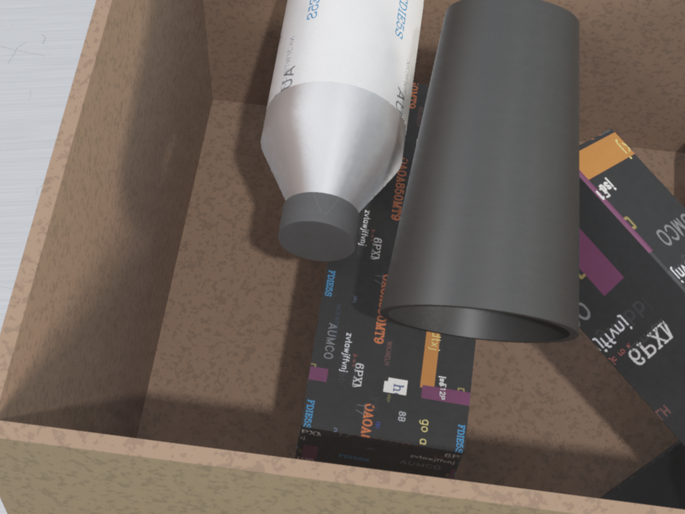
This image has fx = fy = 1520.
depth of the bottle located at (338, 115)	58 centimetres
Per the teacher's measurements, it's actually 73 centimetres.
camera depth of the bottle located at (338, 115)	73 centimetres
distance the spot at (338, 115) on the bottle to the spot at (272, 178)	23 centimetres
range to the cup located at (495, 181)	63 centimetres
